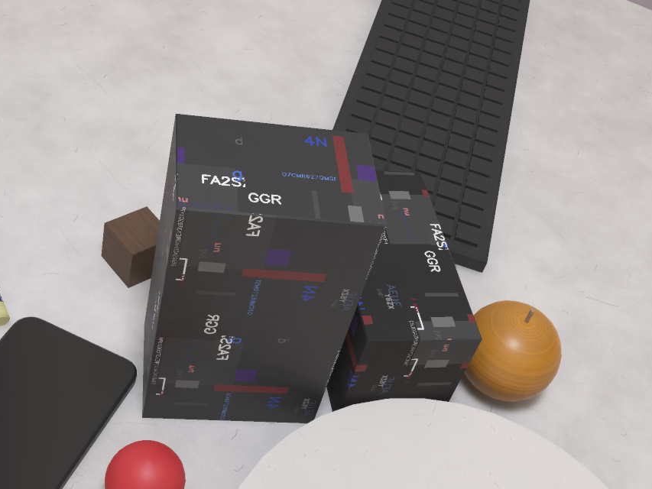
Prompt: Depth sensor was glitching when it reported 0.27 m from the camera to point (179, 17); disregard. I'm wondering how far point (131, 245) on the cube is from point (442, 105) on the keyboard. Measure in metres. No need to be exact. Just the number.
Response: 0.3

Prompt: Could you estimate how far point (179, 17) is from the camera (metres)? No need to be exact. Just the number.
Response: 0.82

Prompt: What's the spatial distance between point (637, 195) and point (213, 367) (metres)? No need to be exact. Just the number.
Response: 0.42

